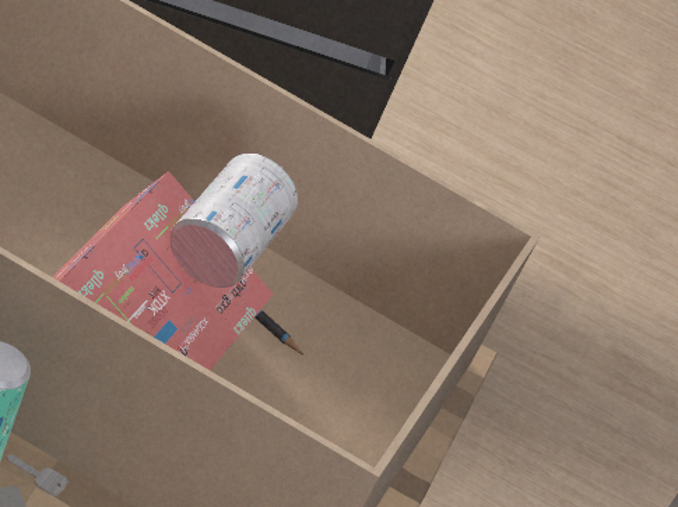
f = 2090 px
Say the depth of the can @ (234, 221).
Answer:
5.9ft
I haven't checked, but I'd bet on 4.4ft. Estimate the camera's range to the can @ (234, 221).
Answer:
5.9ft
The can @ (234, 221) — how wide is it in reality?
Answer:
0.2ft
